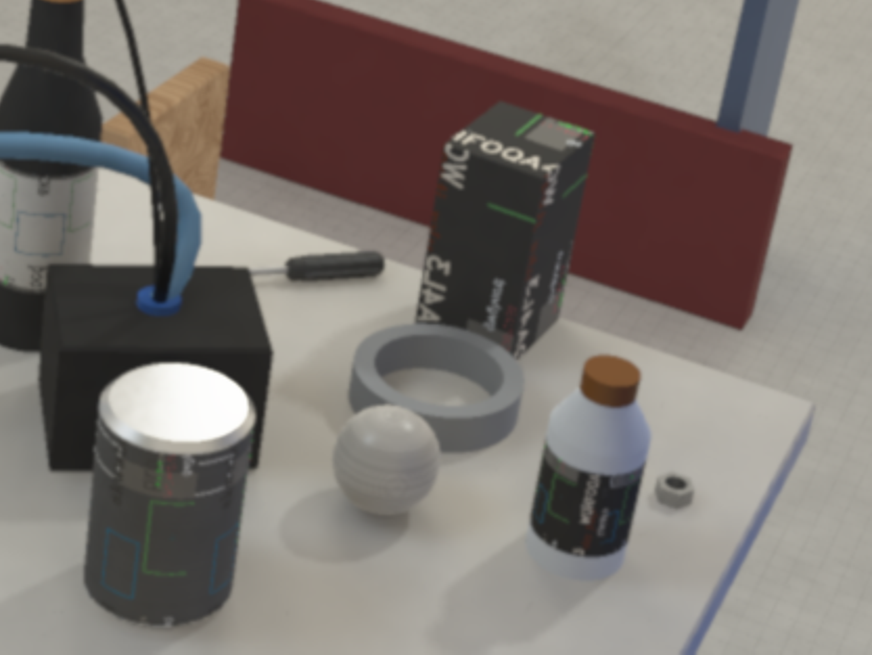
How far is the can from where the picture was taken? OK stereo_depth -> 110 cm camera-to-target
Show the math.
Distance ≈ 110.0 cm (as stated)
There's nothing to calculate: the depth is 110.0 cm.
